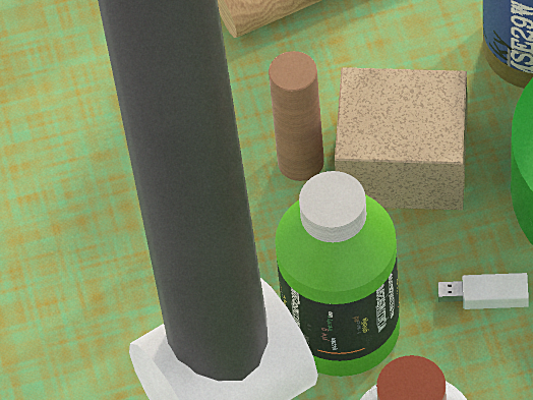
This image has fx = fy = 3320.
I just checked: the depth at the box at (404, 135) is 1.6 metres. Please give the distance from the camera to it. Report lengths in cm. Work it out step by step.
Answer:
Distance = 160.0 cm (from the question)
Answer: 160.0 cm
